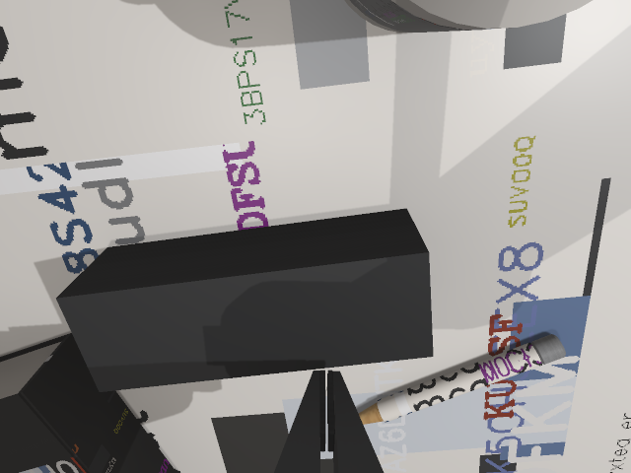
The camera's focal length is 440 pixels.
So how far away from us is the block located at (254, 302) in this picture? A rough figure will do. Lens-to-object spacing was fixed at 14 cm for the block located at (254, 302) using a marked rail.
The stated value is 14 cm.
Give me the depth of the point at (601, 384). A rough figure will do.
Depth: 20 cm.
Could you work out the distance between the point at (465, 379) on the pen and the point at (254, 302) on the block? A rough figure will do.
I get 11 cm.
